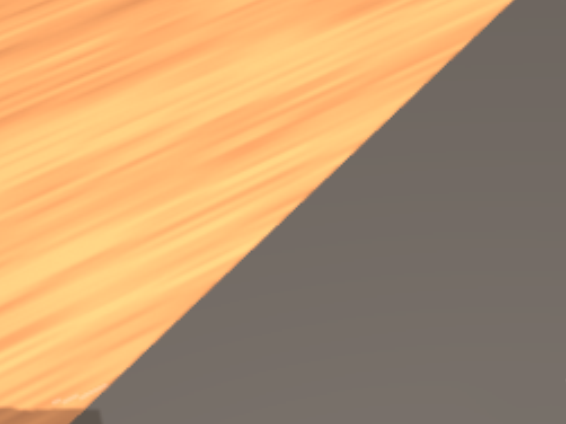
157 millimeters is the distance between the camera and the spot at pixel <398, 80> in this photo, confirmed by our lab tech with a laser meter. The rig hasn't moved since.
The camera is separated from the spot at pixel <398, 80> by 157 millimeters.
